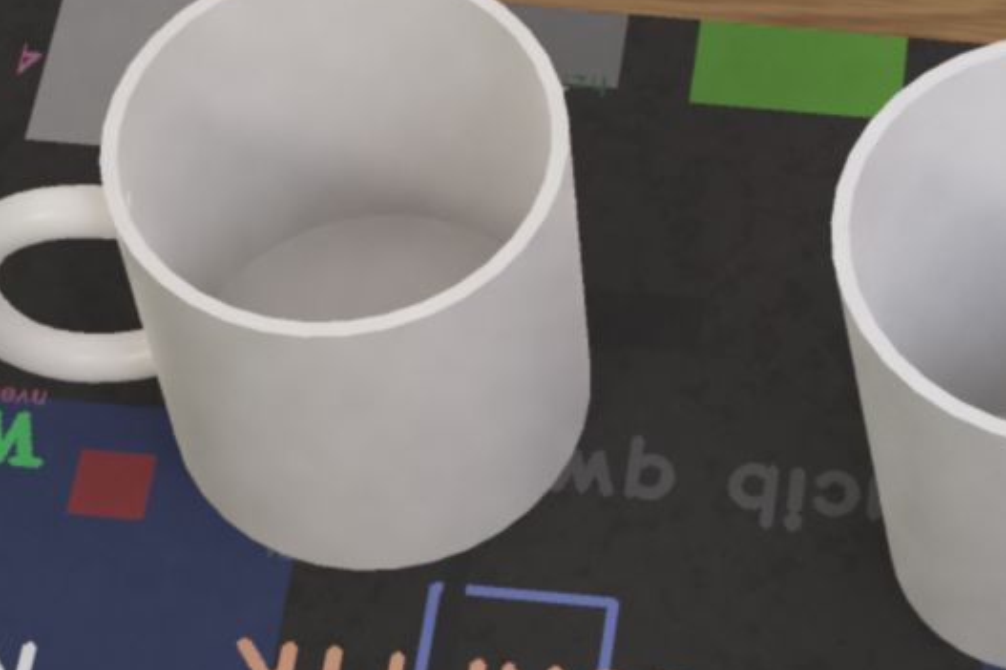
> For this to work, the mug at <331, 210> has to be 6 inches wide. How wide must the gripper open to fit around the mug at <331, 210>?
4.7 inches
